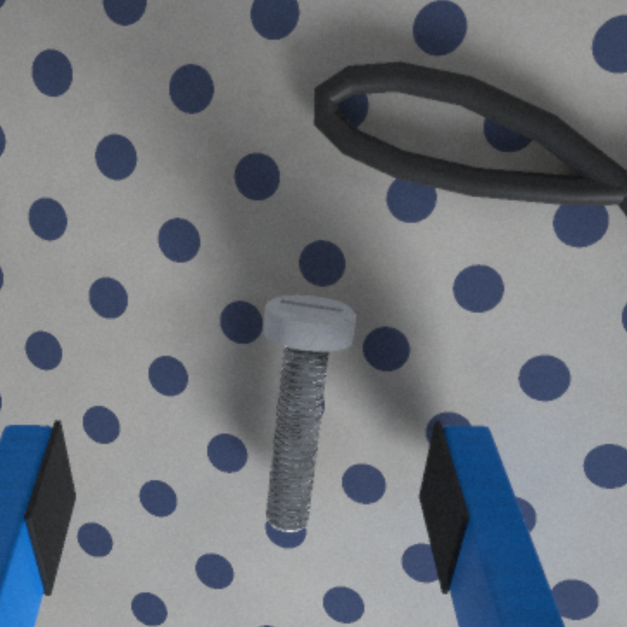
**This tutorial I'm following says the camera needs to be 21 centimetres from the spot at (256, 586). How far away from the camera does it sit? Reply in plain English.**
18 centimetres or so.

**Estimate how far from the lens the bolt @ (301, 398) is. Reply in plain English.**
Approximately 15 centimetres.

